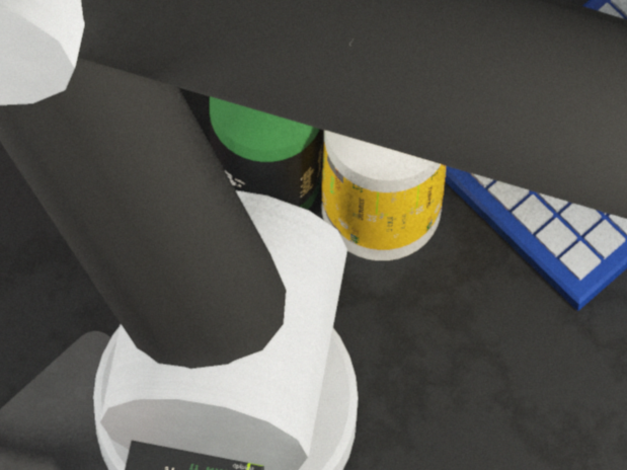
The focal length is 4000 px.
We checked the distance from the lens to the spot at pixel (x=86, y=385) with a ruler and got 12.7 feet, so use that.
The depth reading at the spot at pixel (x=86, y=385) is 12.7 feet.
